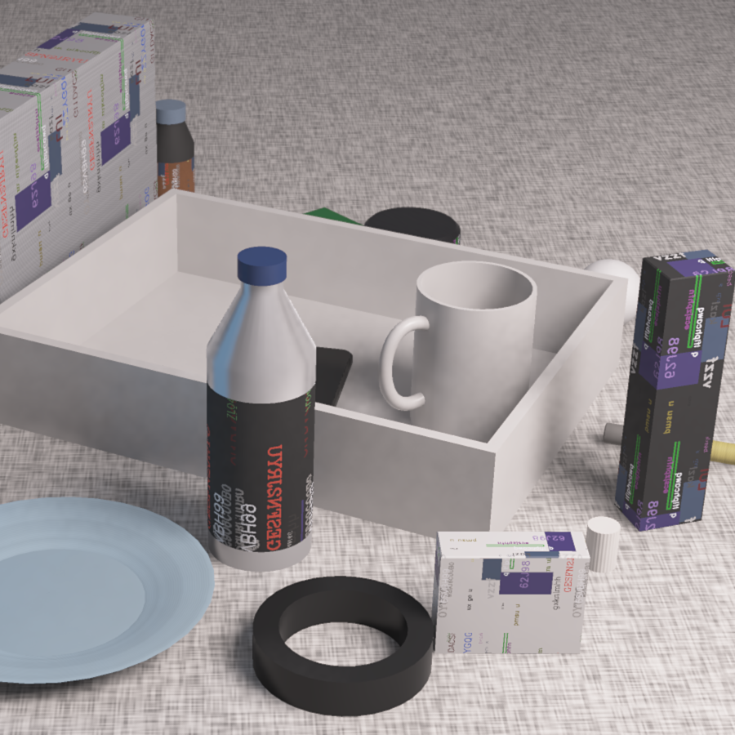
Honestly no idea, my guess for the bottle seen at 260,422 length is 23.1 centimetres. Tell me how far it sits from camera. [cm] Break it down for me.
Physical size ~ 21.1 cm
Opposite edges: (261, 247), (261, 571)
Size in the image = 571 - 247 = 324 px
Focal length ~ 1780 px
Depth = focal length * physical size / size in the image = 1780 * 21.1 / 324 = 115.9 cm
